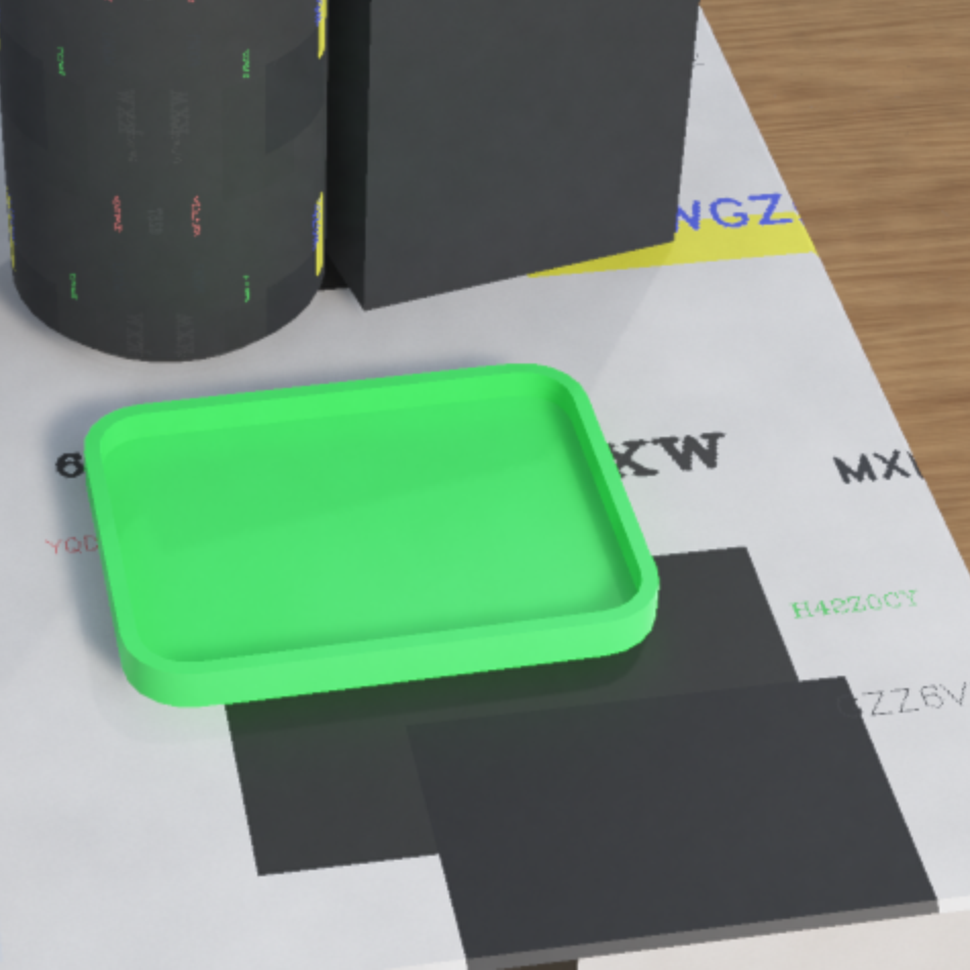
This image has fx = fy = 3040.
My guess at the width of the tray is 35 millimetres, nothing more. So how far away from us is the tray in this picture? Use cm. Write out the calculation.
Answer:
Real size ≈ 12.3 cm
Endpoints: (102, 564), (627, 497)
Size in the image = √((627 - 102)² + (564 - 497)²) = 529 px
Depth = focal length × real size / size in the image = 3040 × 12.3 / 529 = 70.7 cm
